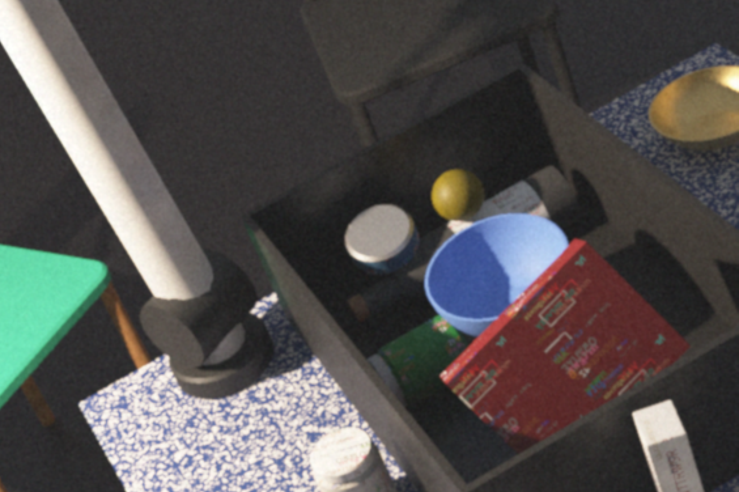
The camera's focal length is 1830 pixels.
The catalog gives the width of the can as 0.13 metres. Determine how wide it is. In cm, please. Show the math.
True size = 13.0 cm, as given
No estimate is needed, so the answer is 13.0 cm.
